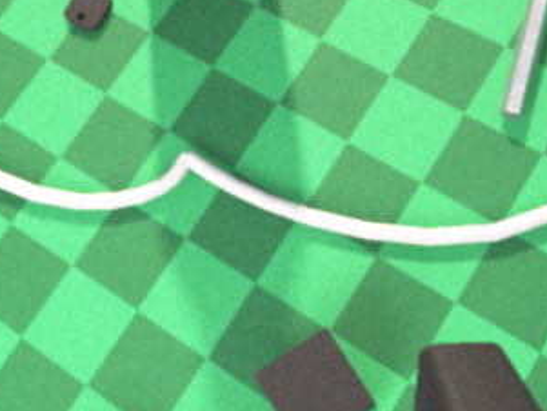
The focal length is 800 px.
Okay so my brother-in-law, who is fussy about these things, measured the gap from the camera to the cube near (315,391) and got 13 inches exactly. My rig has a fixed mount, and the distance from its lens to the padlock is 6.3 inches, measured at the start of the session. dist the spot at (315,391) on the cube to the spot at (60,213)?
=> About 6.5 inches
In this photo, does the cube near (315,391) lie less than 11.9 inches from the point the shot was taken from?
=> No
